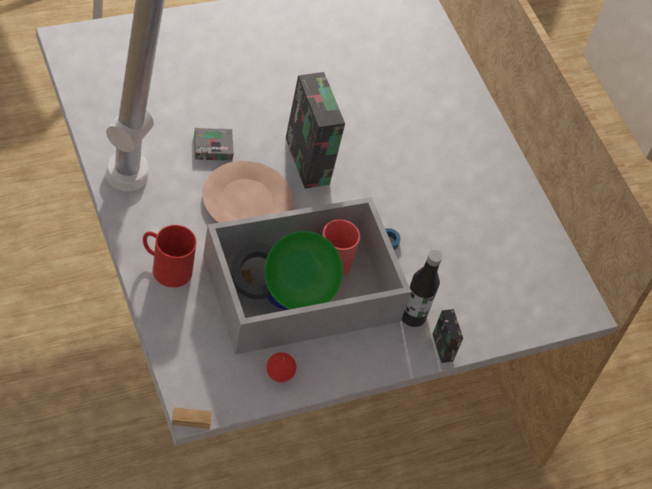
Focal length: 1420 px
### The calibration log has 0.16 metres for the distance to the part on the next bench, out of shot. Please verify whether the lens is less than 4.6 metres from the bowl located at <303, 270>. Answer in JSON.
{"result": true}

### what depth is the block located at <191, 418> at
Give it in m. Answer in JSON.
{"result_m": 2.89}

